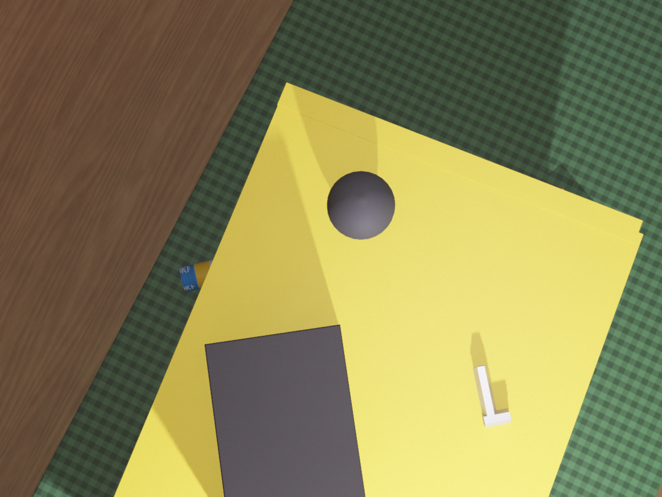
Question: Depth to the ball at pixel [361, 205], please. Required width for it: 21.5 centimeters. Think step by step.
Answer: Real span ≈ 4.3 cm
Opposite edges: (336, 229), (384, 181)
Span in pixels = √((384 - 336)² + (229 - 181)²) = 68 px
Focal length ≈ 1050 px
Depth = focal length · real span / span in pixels = 1050 · 4.3 / 68 = 66.4 cm
